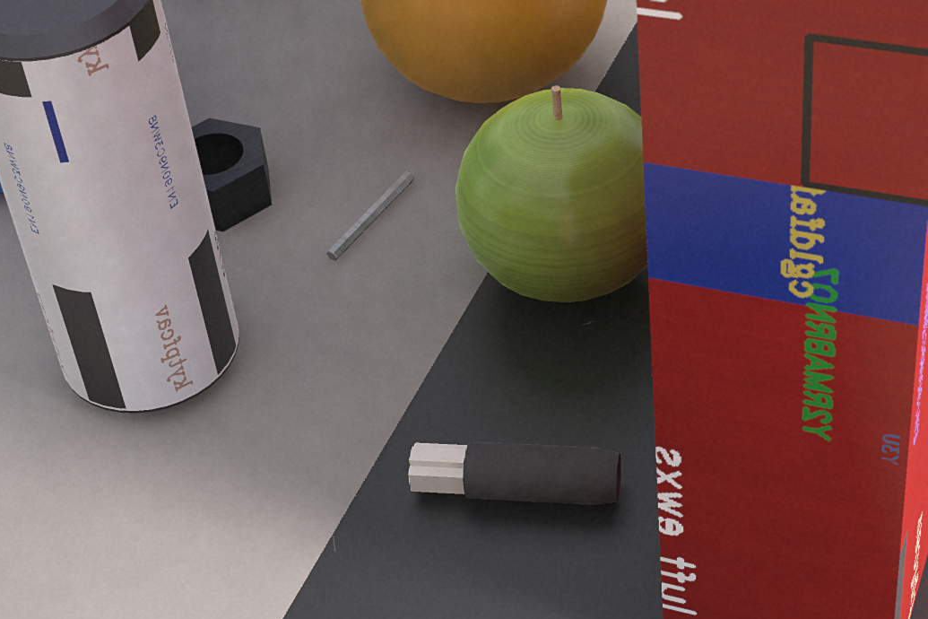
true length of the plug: 56 mm
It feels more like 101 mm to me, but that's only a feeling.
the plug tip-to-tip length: 56 mm
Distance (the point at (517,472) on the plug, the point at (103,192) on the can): 130 mm
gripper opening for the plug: 15 mm
